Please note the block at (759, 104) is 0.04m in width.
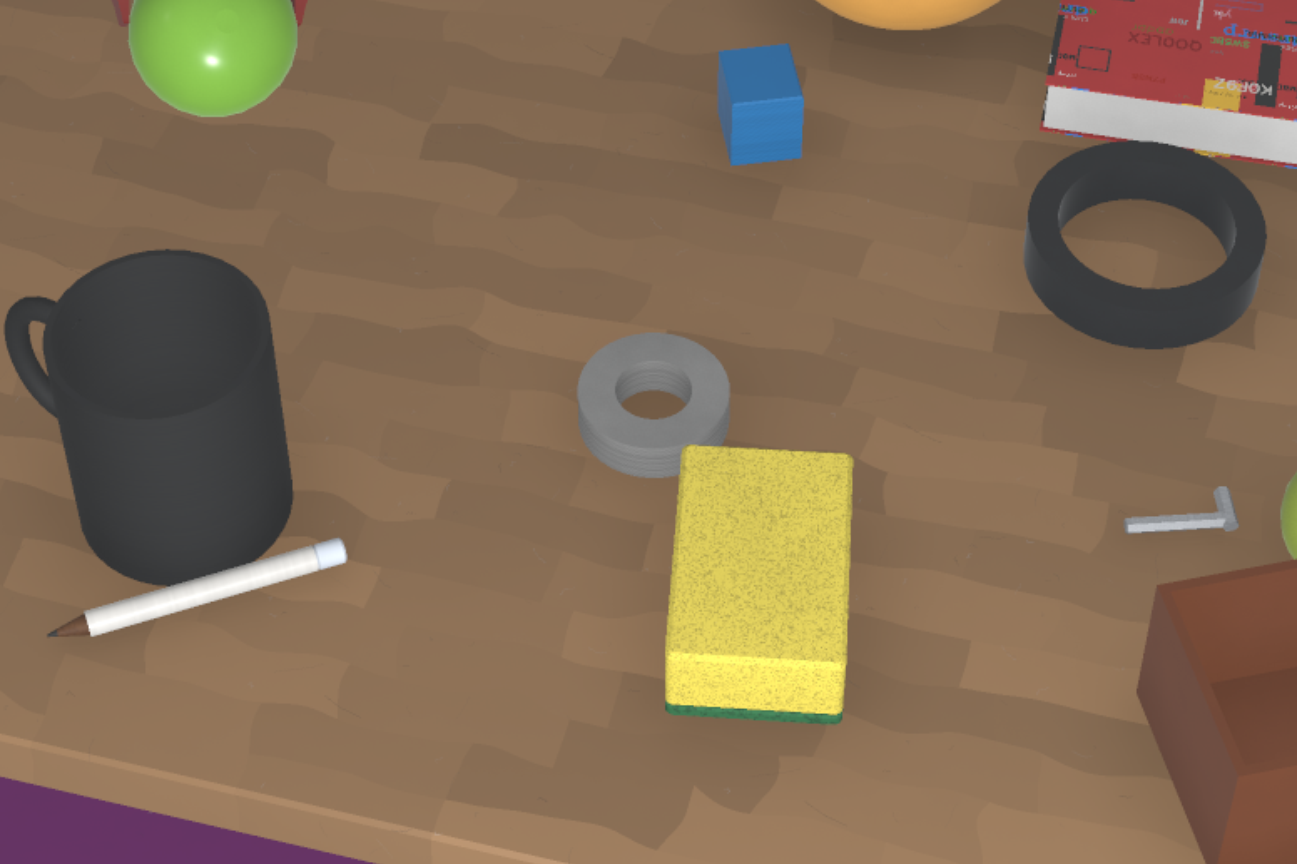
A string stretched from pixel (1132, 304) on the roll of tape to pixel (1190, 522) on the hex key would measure 0.11m.
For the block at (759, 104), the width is 0.04m.
